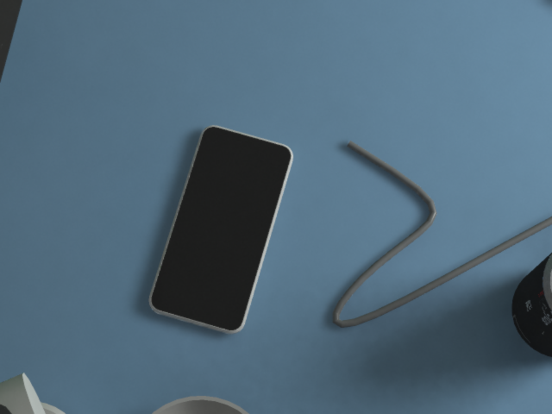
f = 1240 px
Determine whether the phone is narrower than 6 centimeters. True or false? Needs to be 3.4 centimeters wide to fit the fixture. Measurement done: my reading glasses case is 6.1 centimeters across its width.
False.
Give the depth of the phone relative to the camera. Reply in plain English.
The phone sits 97.5 centimeters from the camera.
